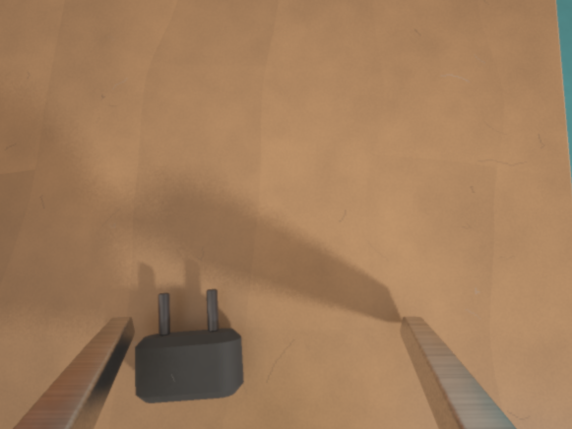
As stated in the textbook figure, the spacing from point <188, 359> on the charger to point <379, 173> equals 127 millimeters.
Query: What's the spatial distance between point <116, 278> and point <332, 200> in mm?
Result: 117 millimeters
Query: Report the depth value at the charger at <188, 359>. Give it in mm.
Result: 150 millimeters
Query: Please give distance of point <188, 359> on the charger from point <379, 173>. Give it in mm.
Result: 127 millimeters
